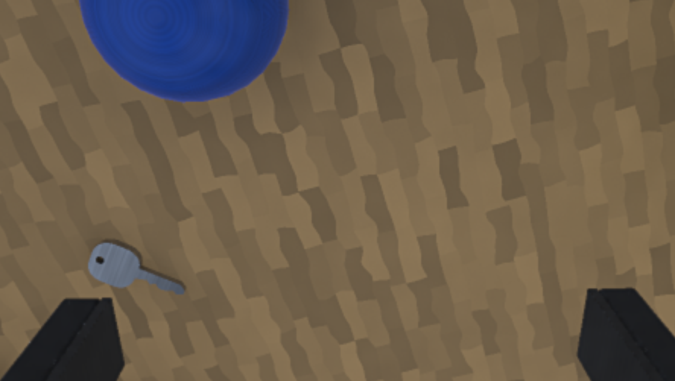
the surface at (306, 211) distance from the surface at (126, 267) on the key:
87 mm
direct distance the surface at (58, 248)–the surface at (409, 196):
162 mm
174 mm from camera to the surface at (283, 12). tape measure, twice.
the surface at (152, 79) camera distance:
166 mm
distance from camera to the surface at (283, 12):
174 mm
